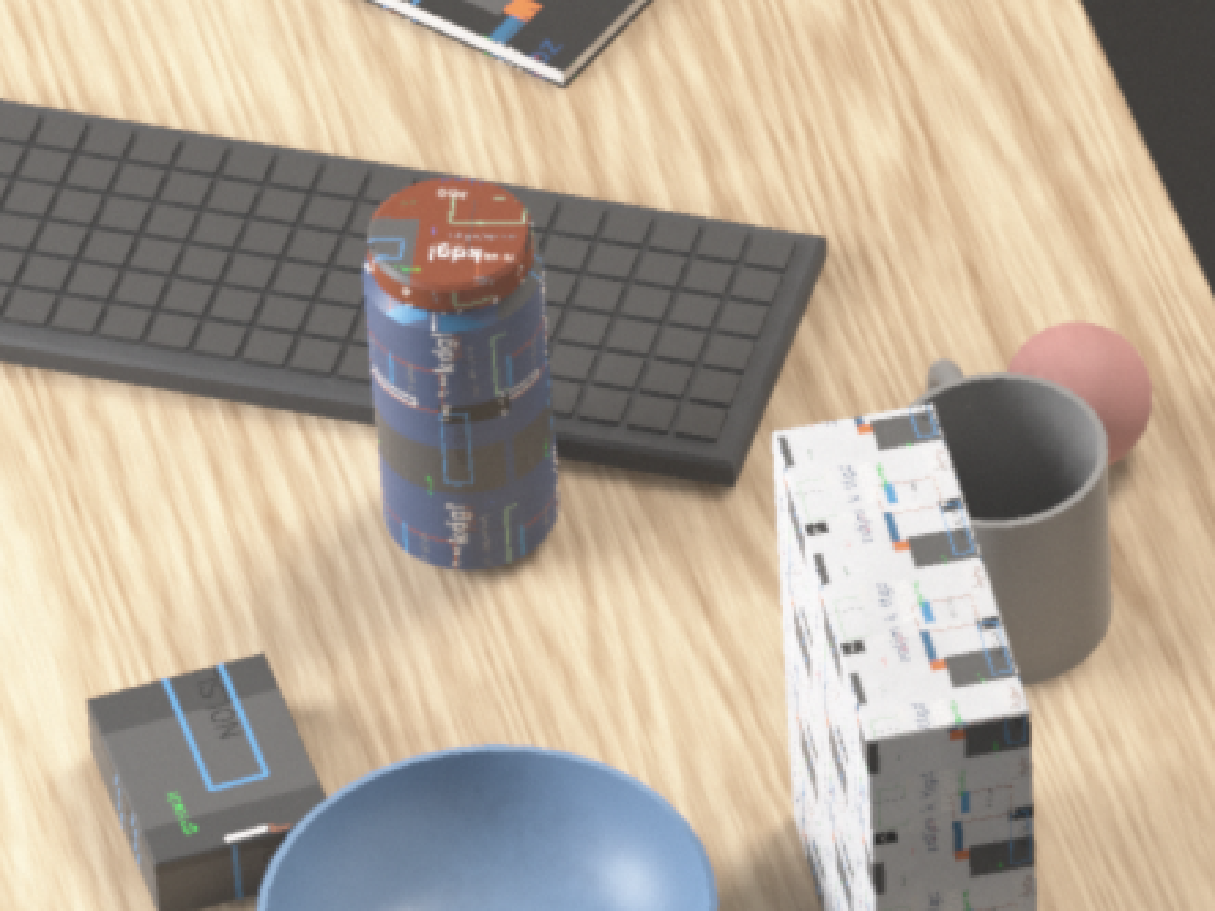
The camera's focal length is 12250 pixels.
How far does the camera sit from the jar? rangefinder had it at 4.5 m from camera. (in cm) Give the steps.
Distance from the camera = 450.0 cm (your figure)
Answer: 450.0 cm
